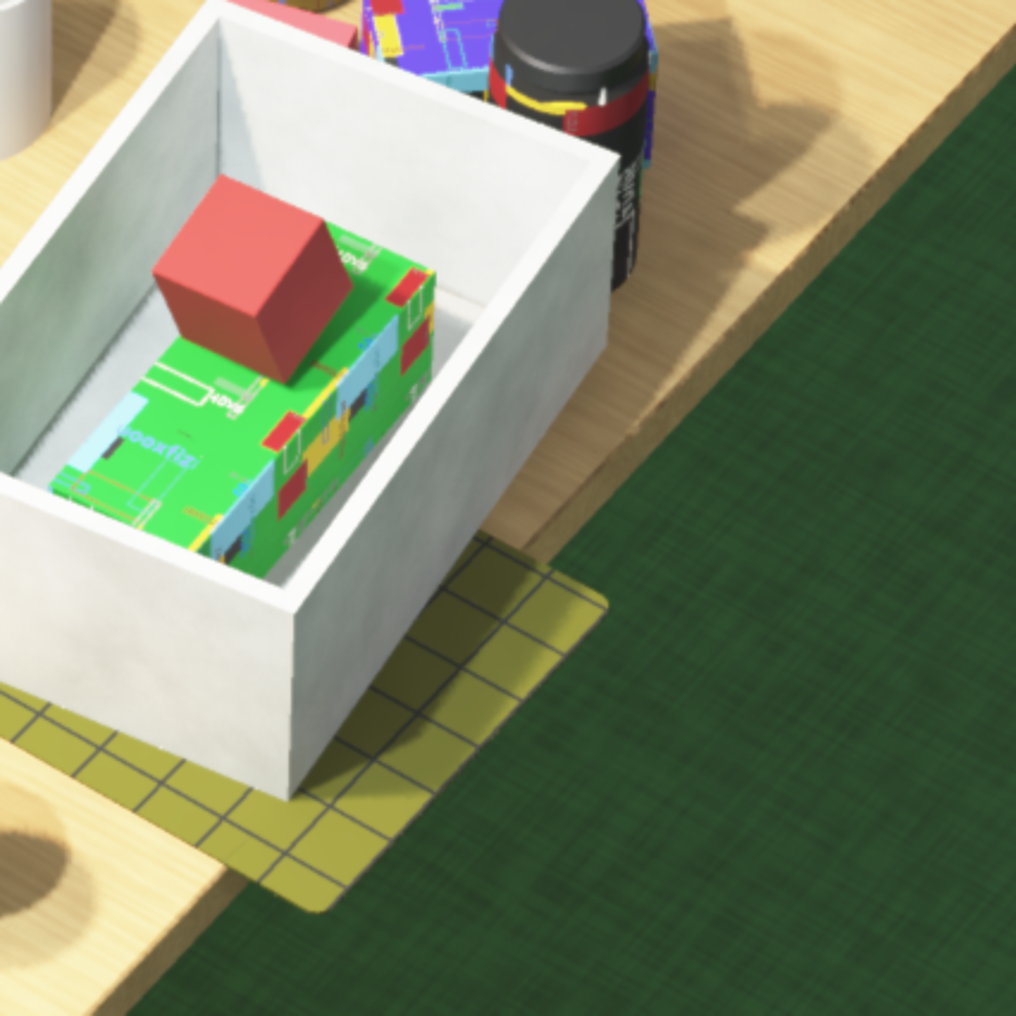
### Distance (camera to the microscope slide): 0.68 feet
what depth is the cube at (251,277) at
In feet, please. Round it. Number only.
13

